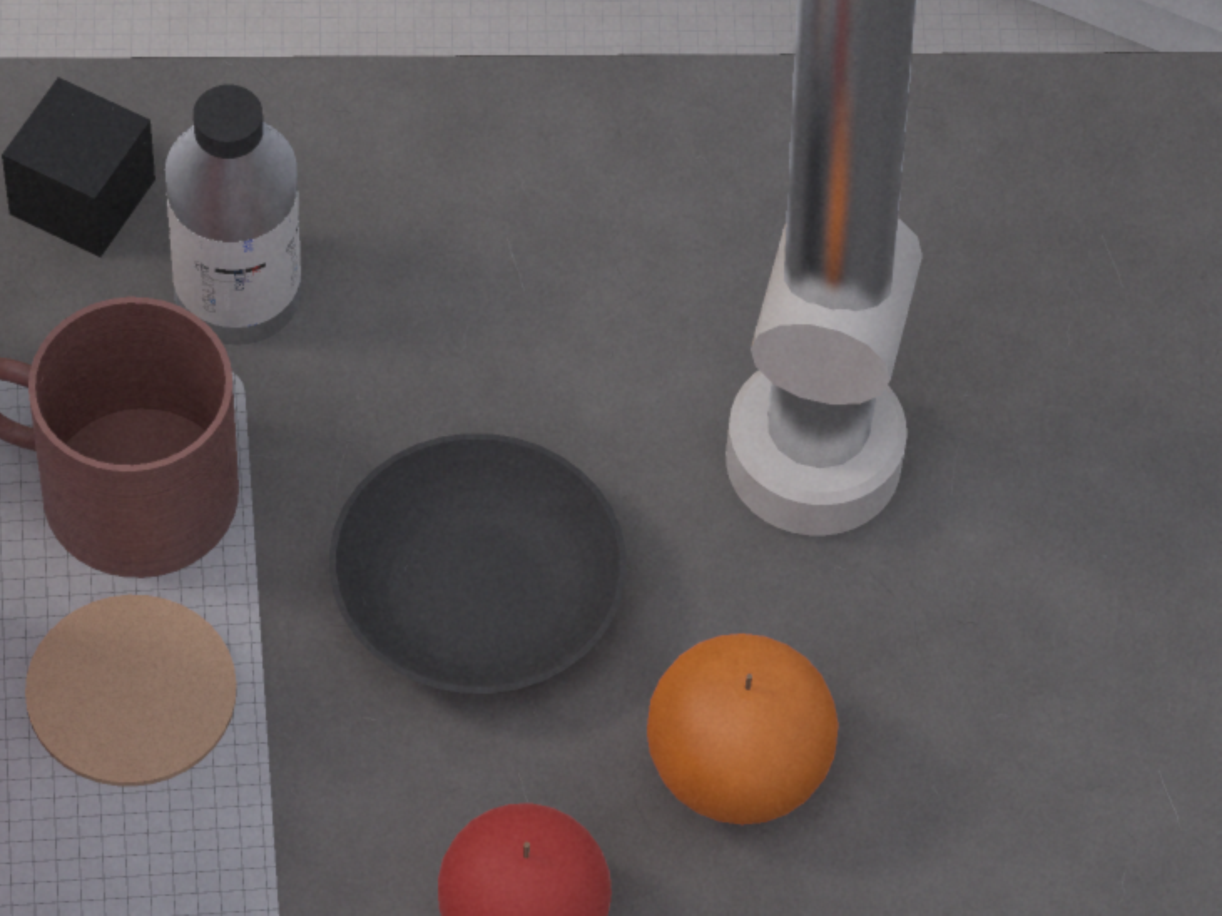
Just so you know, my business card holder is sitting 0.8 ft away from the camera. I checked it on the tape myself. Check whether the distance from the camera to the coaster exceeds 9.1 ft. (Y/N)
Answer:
N
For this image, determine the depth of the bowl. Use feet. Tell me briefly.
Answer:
That's 6.6 ft.
